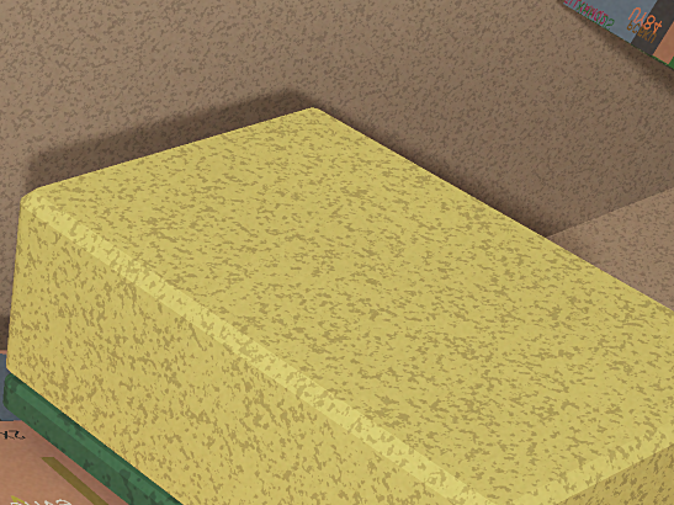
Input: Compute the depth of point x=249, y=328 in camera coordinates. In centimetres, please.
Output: about 29.6 cm
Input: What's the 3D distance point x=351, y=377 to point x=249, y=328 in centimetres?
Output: about 1.7 cm
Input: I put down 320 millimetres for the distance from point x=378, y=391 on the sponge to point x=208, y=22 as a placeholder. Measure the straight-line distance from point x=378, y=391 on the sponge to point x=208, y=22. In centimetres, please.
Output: about 12.6 cm
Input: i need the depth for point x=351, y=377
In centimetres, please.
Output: about 28.9 cm
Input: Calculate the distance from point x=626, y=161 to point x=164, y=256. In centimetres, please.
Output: about 19.5 cm
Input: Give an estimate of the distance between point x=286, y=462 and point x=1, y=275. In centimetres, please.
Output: about 12.8 cm
